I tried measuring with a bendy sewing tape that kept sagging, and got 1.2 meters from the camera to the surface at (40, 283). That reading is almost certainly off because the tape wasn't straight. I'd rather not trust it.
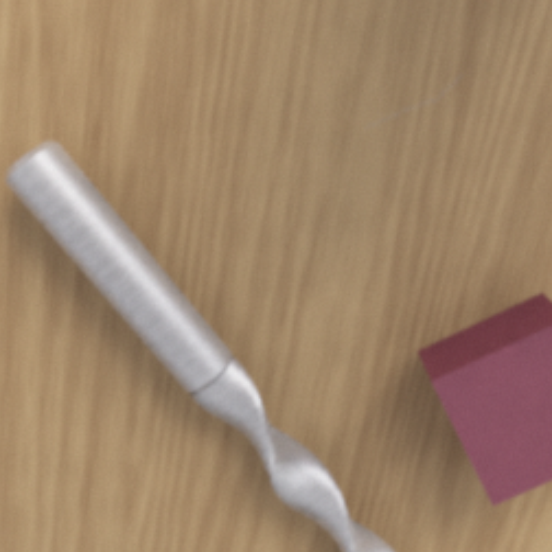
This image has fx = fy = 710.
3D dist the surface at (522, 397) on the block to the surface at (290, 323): 0.05 meters
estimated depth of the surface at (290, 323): 0.15 meters
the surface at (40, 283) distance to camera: 0.15 meters
